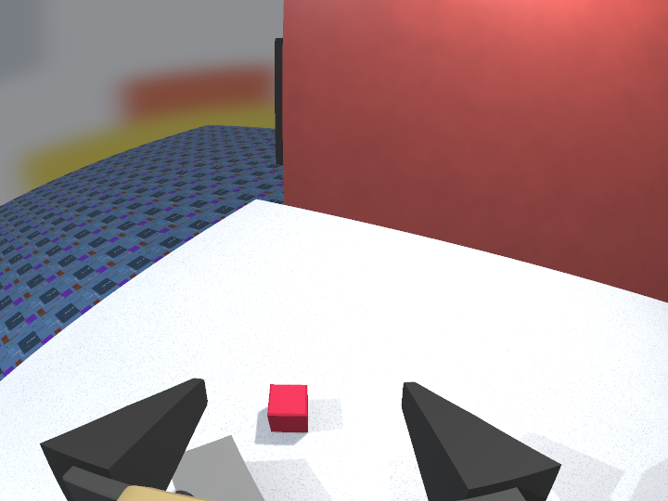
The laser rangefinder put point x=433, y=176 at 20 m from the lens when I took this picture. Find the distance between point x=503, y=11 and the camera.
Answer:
13 in
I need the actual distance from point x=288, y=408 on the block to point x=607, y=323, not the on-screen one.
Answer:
14 in
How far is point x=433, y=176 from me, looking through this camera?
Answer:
That 20 m doesn't fit this picture. I'd estimate 20 in.
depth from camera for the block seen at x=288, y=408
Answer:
8 in
